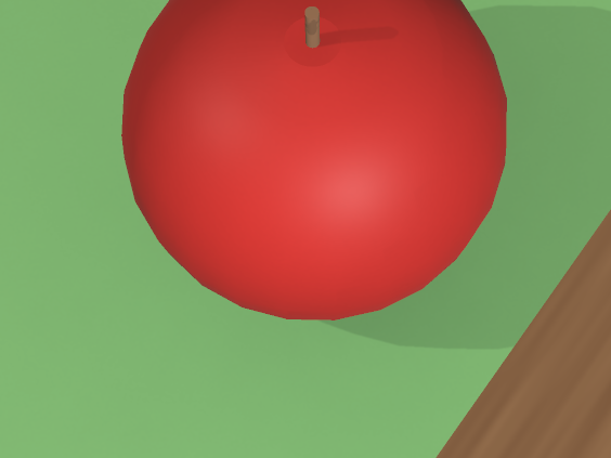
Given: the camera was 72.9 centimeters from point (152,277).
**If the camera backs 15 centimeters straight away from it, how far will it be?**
87.9 centimeters

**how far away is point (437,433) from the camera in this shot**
71.4 centimeters

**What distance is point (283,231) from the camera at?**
67.8 centimeters

